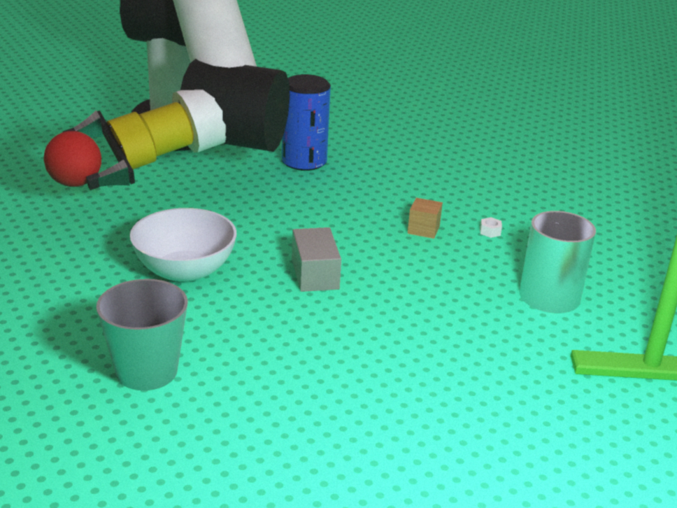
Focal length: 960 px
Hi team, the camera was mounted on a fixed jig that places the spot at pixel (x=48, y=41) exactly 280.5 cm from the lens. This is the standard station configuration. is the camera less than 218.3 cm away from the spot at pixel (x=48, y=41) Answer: No
